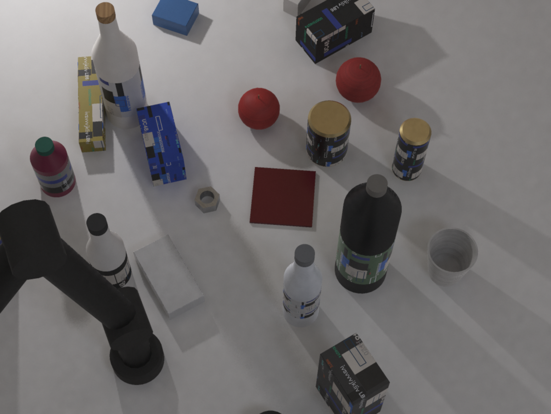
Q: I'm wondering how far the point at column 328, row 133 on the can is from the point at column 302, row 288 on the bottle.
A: 0.31 metres.
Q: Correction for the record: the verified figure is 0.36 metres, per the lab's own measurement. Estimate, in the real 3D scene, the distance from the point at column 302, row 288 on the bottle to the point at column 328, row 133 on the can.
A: 0.36 metres.
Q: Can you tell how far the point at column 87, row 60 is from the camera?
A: 2.28 metres.
